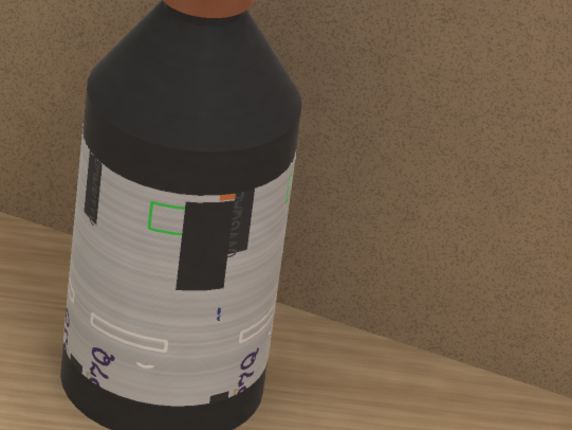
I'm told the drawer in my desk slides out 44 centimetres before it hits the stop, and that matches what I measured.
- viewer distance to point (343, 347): 105.4 centimetres
